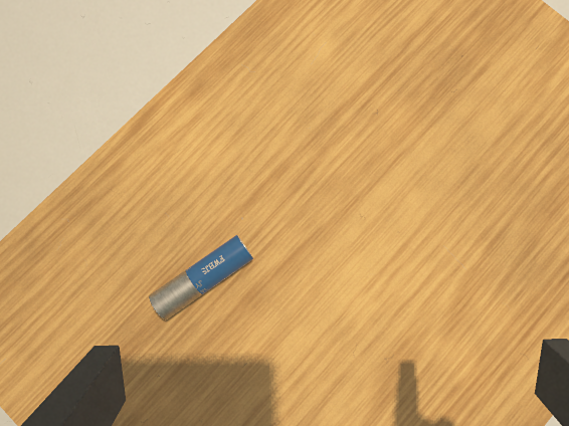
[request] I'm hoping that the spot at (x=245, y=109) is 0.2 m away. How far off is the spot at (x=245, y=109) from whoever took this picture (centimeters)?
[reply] Approximately 23.1 cm.
